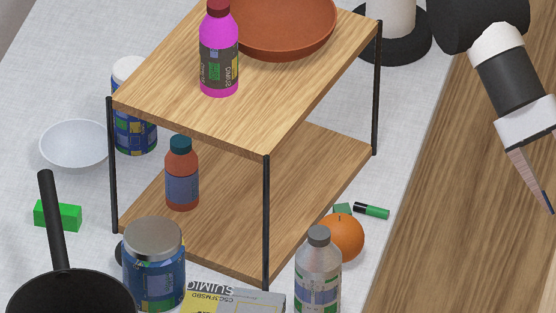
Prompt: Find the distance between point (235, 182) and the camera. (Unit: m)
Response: 3.39 metres.

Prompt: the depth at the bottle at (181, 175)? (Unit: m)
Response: 3.3 metres.

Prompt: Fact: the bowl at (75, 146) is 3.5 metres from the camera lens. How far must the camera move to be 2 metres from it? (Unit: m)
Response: 1.5 metres.

